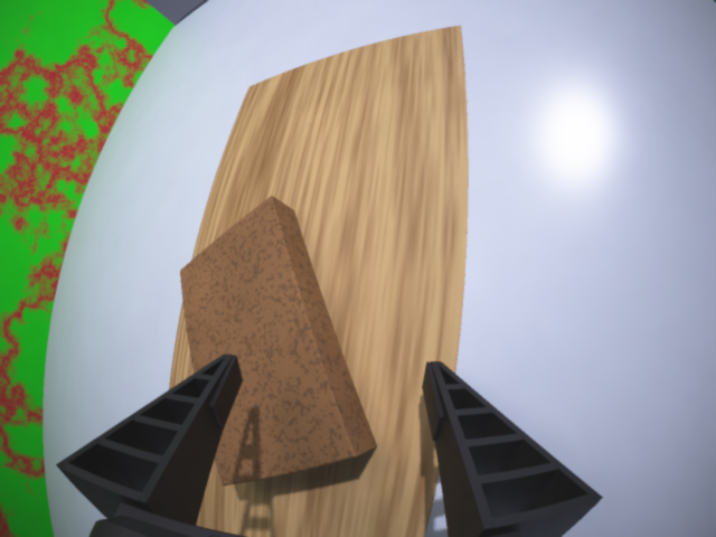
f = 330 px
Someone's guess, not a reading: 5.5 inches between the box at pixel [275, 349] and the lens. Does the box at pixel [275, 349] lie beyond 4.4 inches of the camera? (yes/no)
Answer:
yes
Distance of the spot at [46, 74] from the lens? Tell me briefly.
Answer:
Maybe 14.6 inches.
